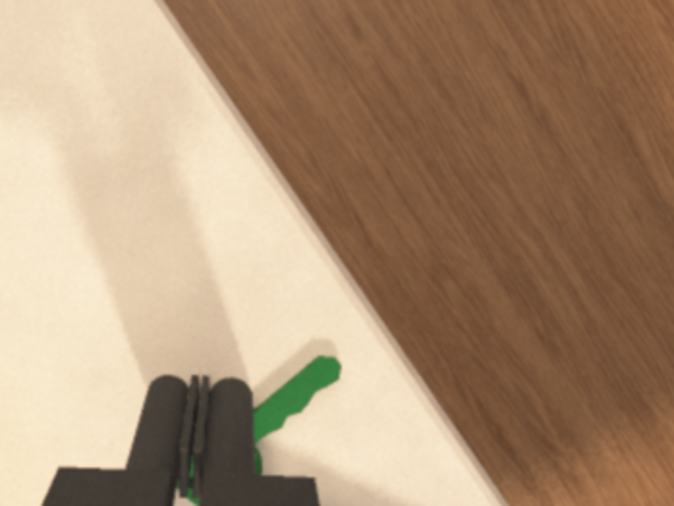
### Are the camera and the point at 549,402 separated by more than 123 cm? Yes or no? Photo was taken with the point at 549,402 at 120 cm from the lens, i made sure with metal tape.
No

